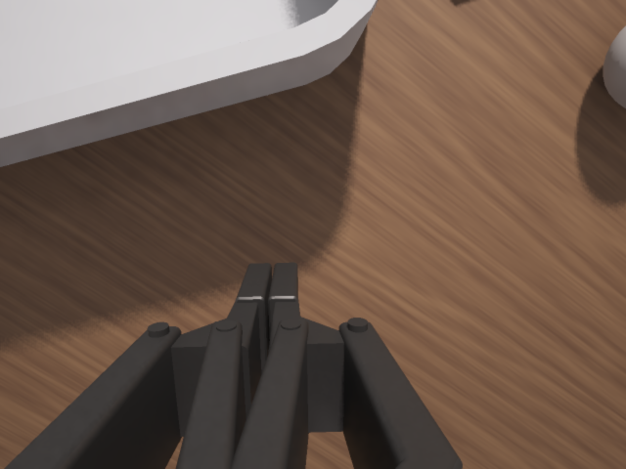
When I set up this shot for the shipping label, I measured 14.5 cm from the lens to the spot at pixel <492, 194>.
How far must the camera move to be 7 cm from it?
7.5 cm
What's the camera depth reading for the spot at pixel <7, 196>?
14.4 cm
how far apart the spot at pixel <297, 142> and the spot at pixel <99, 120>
6.1 cm
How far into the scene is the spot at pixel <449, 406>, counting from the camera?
16.4 cm
